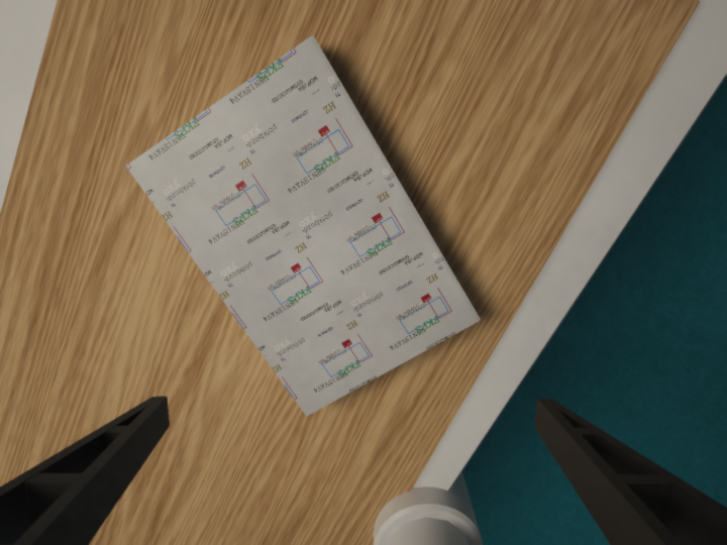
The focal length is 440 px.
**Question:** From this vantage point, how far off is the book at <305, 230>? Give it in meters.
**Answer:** 0.296

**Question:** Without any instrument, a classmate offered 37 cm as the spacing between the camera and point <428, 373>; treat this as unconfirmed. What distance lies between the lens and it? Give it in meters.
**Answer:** 0.348

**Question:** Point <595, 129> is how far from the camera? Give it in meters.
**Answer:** 0.302

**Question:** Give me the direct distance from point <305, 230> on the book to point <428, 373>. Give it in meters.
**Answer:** 0.149

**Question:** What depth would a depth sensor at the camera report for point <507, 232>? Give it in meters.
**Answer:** 0.32

